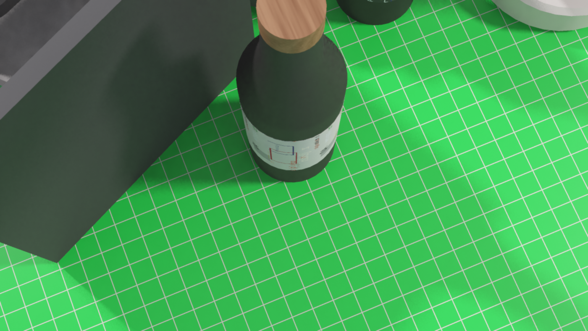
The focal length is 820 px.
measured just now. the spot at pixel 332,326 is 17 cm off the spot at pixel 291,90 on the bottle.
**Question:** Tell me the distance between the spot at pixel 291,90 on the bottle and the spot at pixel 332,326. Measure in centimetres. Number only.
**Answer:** 17

